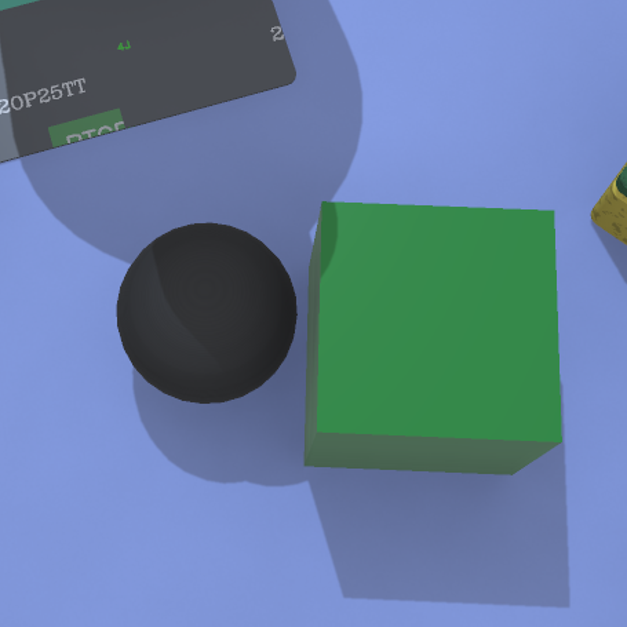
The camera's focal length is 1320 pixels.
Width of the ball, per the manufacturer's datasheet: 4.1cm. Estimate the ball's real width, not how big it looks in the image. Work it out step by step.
Physical size ≈ 4.1 cm, as given
Answer: 4.1 cm
